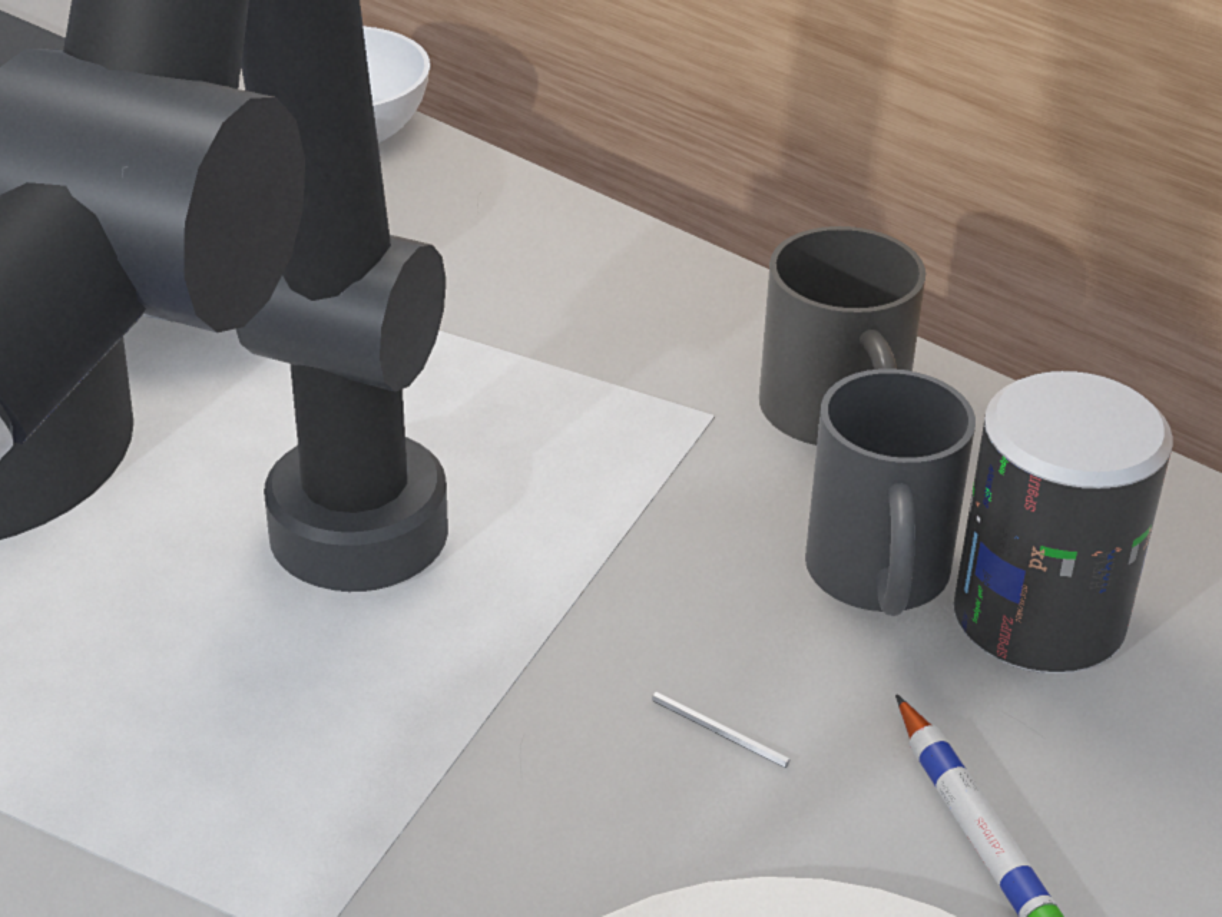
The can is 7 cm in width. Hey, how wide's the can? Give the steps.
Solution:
Physical size ≈ 7.0 cm (as stated)
There's nothing to calculate: the width is 7.0 cm.
